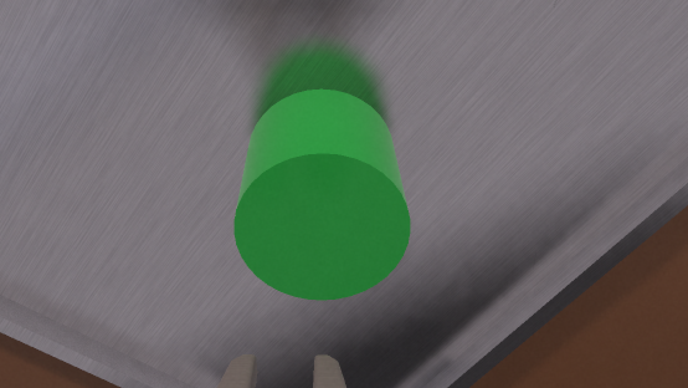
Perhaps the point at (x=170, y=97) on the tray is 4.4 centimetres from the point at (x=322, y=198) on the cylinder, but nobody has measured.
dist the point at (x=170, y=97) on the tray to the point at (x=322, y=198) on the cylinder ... 5.1 centimetres.
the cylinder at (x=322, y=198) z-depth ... 13.7 centimetres.
